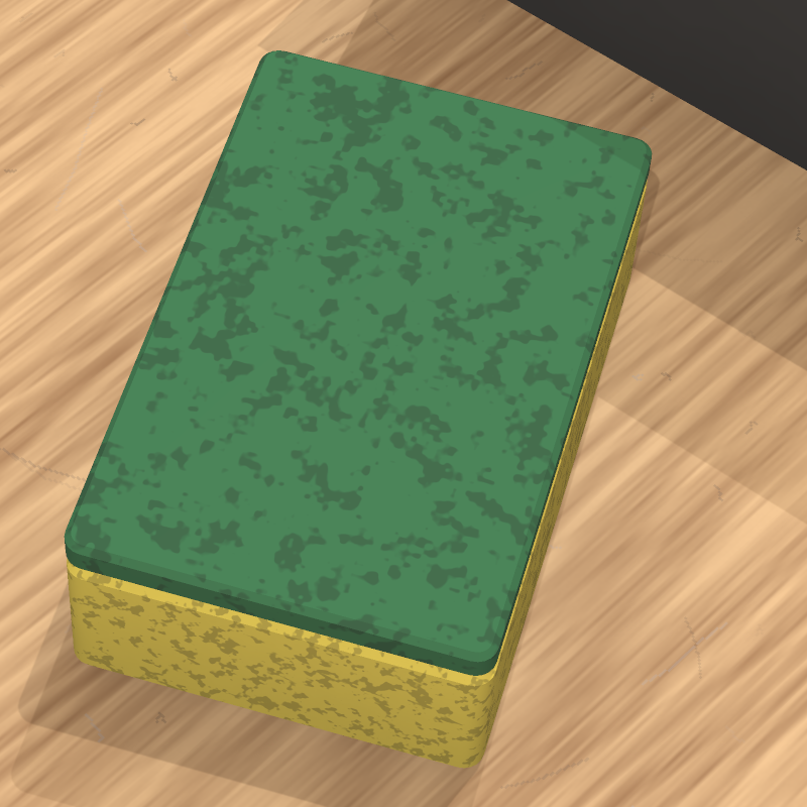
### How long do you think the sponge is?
The true length of the sponge, not its pixel size, is 104 mm.

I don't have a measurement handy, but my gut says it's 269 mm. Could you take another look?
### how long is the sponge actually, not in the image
The longest visible dimension of the sponge is 104 mm.

